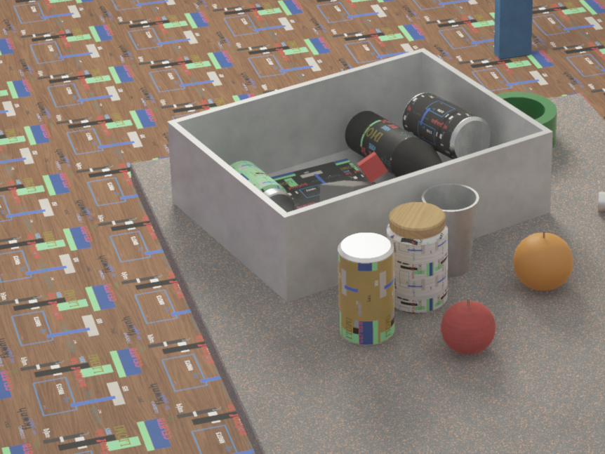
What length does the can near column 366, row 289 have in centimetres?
13 cm
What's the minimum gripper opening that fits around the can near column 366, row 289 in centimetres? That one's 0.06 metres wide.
6 cm
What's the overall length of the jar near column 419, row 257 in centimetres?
12 cm
